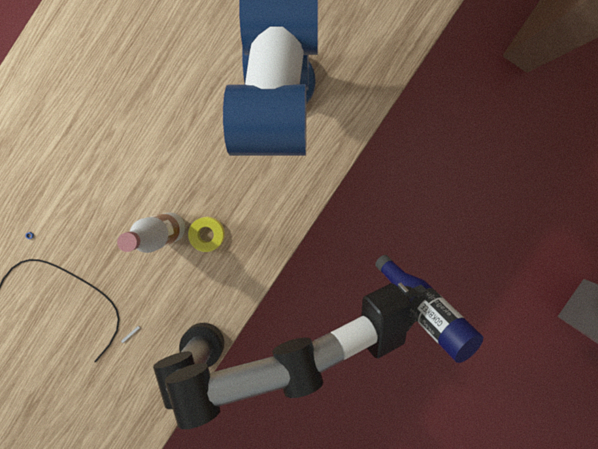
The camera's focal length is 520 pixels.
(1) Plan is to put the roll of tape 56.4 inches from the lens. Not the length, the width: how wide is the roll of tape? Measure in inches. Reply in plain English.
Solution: Edge to edge, the roll of tape spans 2.8 inches.
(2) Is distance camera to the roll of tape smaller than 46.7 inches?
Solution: yes
